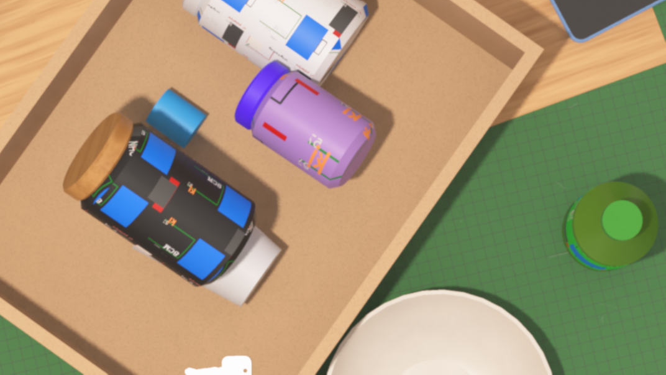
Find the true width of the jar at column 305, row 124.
0.06 m
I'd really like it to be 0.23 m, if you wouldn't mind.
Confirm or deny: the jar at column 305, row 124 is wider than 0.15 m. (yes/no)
No
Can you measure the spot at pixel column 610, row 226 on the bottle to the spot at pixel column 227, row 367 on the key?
0.33 m
